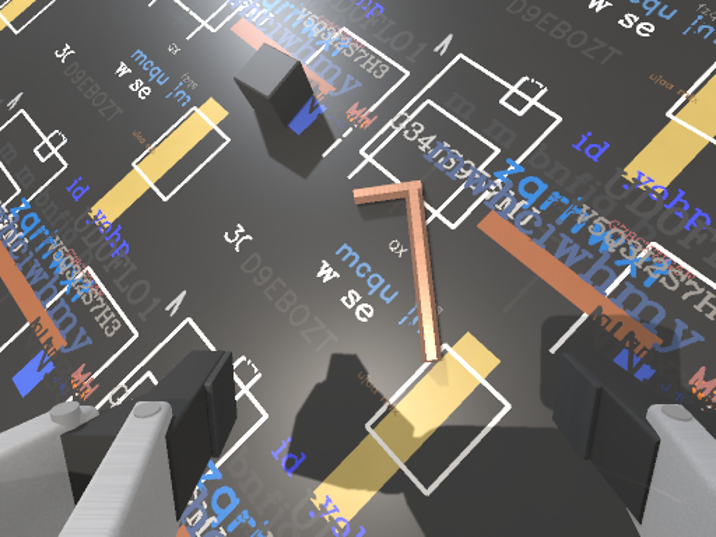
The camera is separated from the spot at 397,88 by 8.8 inches.
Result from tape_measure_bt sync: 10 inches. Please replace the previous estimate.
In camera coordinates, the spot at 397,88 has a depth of 10 inches.
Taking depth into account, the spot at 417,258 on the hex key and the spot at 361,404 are 3 inches apart.
